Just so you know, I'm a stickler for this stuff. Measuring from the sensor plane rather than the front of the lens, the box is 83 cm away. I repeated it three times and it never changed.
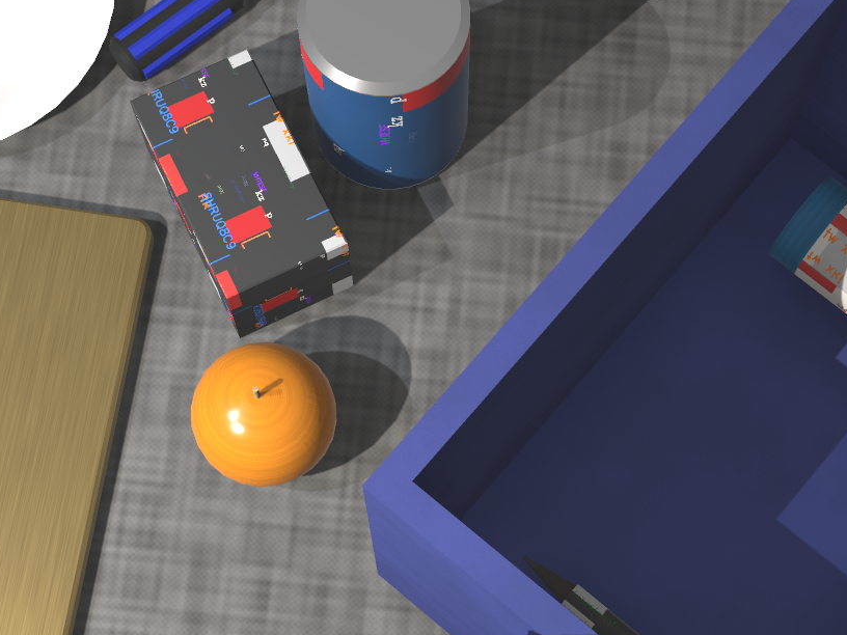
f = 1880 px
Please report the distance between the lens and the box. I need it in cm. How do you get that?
Depth = 83.0 cm (given)
There's nothing to calculate: the depth is 83.0 cm.
